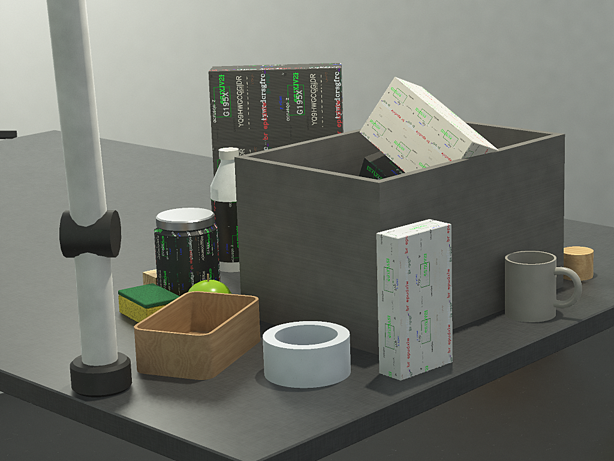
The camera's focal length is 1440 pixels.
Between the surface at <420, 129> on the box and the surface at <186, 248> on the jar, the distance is 0.36 m.
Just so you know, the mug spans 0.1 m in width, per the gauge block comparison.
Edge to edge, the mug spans 0.1 m.
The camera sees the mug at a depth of 1.91 m.
